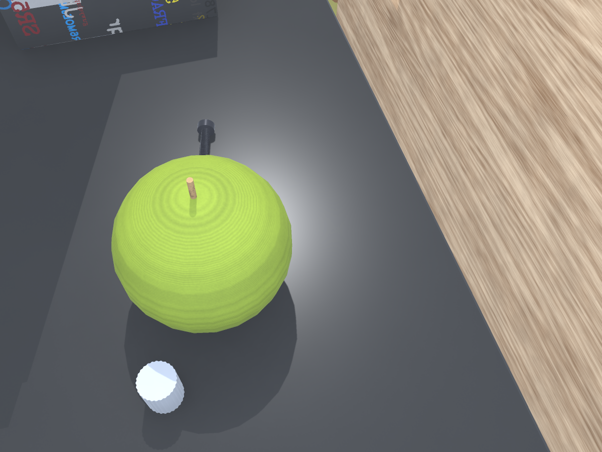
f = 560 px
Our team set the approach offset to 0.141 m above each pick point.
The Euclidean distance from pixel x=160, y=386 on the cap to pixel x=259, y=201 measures 0.083 m.
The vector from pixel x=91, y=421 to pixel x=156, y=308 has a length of 0.061 m.
